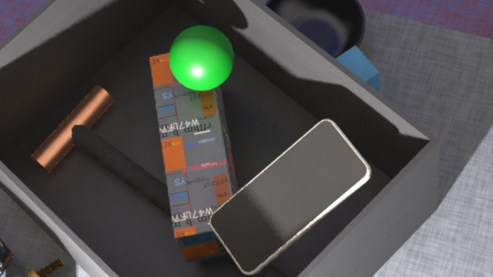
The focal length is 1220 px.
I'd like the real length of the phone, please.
about 15.7 cm
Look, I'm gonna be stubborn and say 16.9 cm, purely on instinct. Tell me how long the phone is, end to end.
about 15.7 cm
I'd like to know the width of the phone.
about 7.6 cm
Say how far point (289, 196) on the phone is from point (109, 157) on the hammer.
about 24.6 cm
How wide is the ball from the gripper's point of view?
about 6.5 cm
